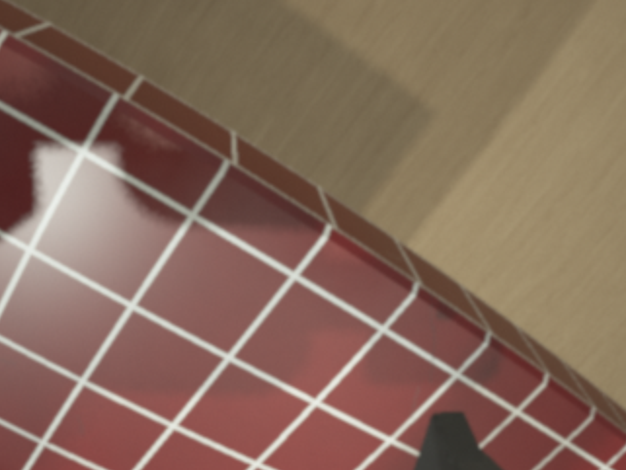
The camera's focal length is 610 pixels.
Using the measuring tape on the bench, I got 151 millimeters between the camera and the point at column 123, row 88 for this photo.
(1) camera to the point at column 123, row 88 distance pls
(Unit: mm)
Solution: The camera is 151 millimeters from the point at column 123, row 88.
